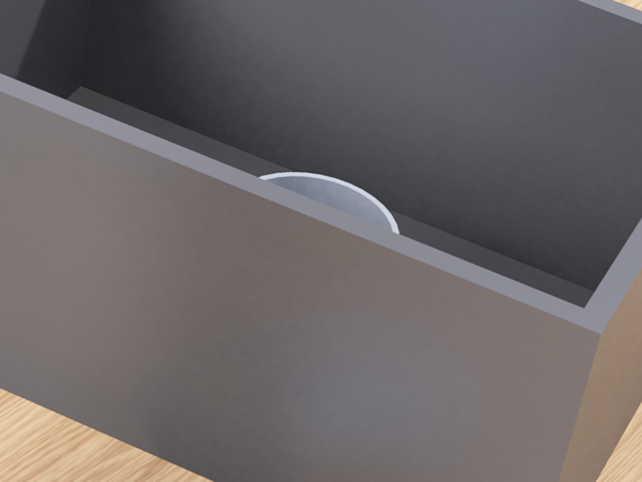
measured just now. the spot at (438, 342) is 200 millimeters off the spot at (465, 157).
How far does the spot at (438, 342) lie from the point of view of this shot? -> 836 millimeters.
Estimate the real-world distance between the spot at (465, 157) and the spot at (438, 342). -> 200 millimeters.
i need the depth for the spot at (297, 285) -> 848 millimeters.
